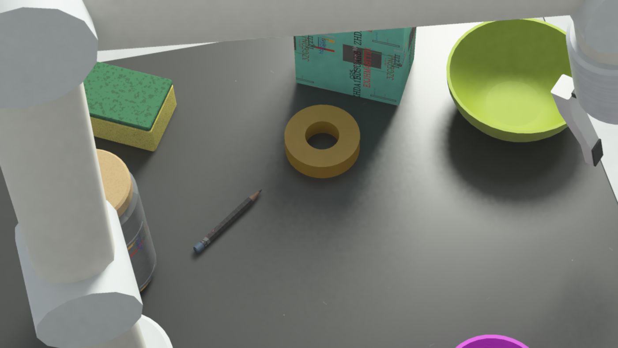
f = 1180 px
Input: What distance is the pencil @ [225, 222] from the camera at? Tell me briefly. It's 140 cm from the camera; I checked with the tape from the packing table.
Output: In camera coordinates, the pencil @ [225, 222] has a depth of 140 cm.
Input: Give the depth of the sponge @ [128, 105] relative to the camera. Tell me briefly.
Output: The sponge @ [128, 105] sits 144.3 cm from the camera.
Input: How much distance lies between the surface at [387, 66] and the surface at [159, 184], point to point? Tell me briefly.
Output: Going straight from the surface at [387, 66] to the surface at [159, 184] covers 31.3 cm.
